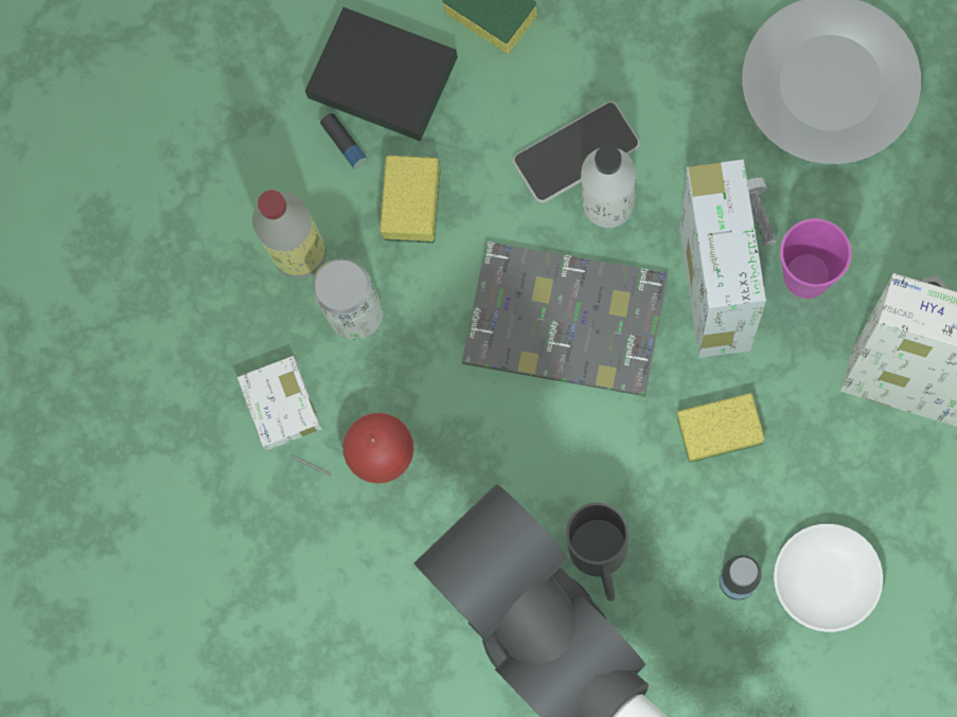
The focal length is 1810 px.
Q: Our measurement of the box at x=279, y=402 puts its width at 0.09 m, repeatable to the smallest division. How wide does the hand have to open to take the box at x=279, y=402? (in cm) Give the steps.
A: Real span = 9.0 cm (as stated)
No estimate is needed, so the answer is 9.0 cm.
